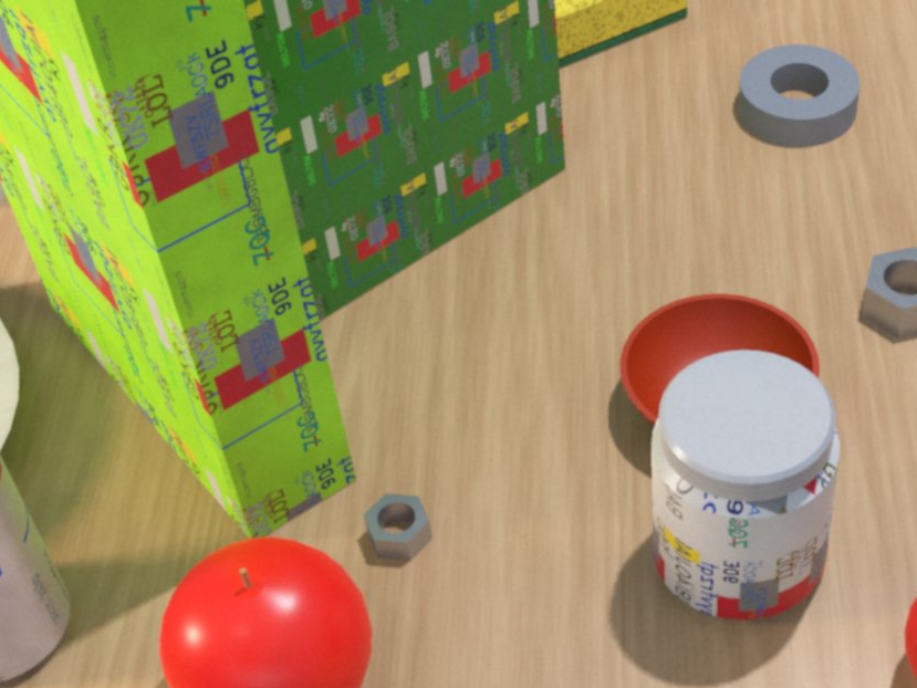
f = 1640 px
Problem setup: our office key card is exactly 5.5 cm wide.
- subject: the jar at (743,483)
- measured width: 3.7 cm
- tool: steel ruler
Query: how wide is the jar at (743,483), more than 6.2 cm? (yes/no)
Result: no
